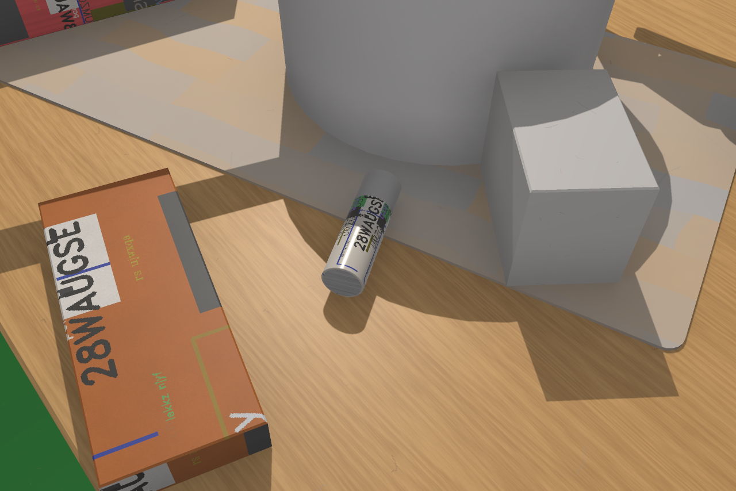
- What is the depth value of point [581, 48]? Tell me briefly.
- Maybe 15.3 in.
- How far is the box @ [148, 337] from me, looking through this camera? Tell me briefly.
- Around 12.4 in.
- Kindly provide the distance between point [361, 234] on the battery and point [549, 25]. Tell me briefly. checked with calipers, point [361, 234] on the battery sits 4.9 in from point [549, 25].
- I get 4.9 in.
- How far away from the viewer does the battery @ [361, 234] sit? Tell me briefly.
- 12.7 in from the camera.
